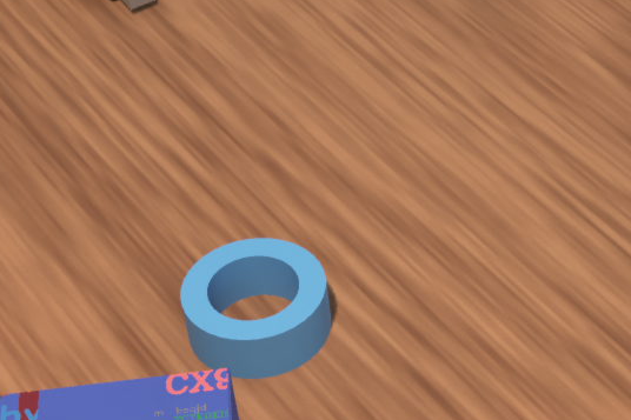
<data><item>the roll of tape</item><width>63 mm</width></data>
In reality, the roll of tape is 63 mm wide.
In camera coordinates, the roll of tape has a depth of 836 mm.
